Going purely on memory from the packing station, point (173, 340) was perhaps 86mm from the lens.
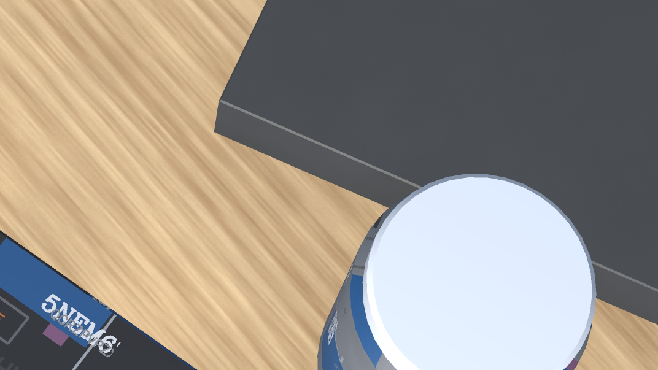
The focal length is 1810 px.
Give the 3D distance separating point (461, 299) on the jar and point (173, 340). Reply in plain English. They're about 170mm apart.
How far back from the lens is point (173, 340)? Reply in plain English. 758mm, roughly.
